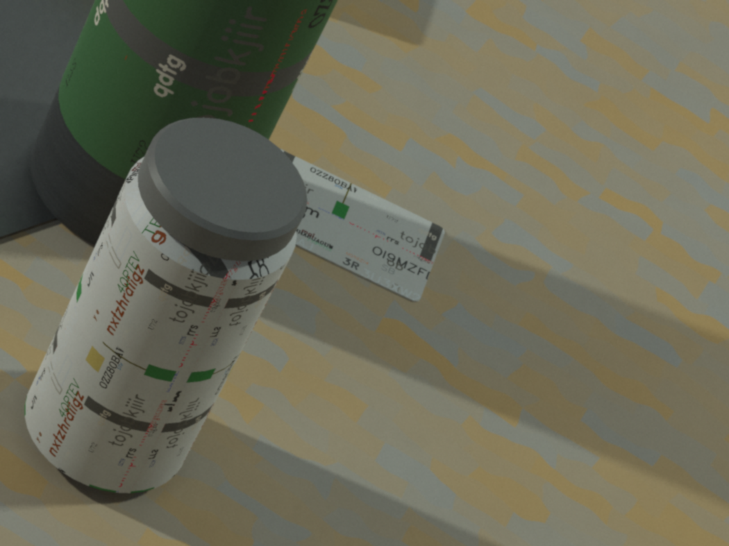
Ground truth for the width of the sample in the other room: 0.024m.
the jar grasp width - 0.065m.
